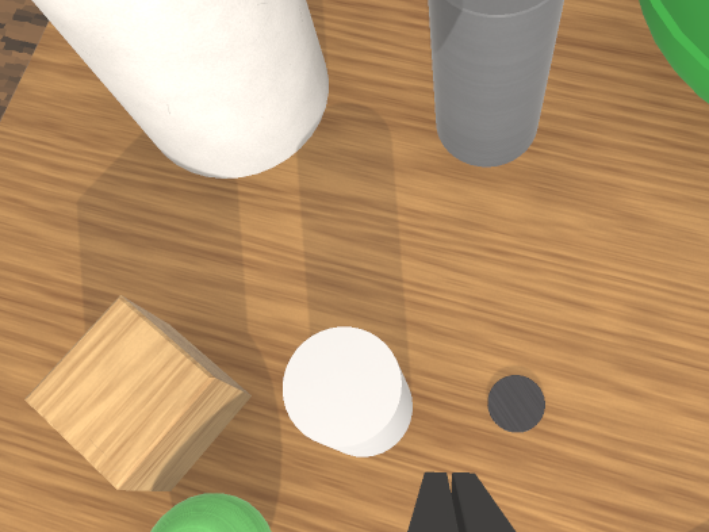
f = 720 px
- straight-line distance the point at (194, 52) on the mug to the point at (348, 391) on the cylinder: 10.5 cm
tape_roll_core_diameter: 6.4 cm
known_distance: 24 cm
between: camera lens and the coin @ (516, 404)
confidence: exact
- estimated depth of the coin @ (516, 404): 24 cm
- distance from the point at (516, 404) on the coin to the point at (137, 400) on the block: 12.1 cm
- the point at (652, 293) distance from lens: 24.7 cm
